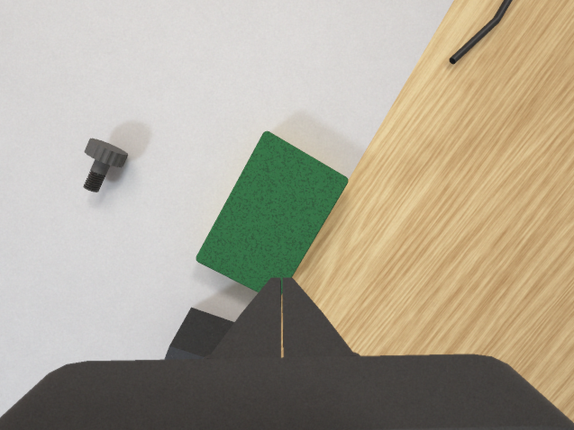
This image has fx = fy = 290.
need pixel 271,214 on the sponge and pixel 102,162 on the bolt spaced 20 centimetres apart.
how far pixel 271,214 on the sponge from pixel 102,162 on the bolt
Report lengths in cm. 11.6 centimetres
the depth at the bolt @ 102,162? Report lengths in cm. 19.2 centimetres
